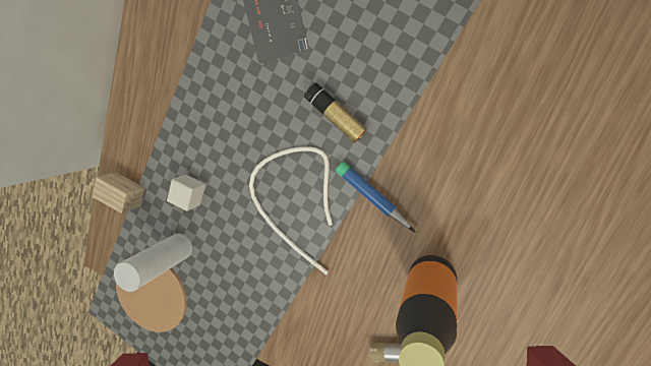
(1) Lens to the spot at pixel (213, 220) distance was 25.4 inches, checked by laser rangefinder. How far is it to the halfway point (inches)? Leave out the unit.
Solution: 12.7
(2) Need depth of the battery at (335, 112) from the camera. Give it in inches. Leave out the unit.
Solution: 20.6
